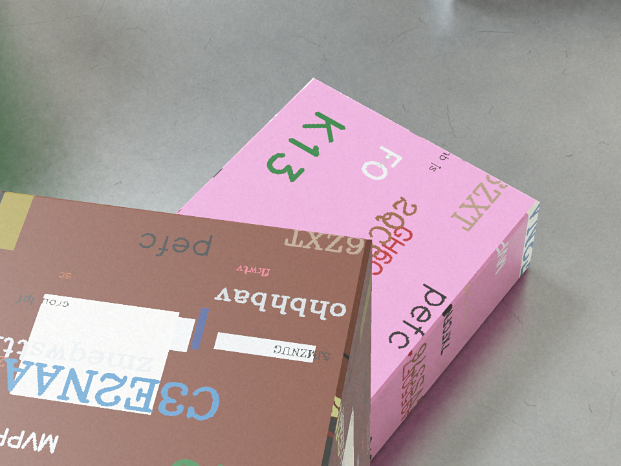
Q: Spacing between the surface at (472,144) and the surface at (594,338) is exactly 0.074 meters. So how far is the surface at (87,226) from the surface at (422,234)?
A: 0.171 meters
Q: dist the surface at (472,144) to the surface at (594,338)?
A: 0.074 meters
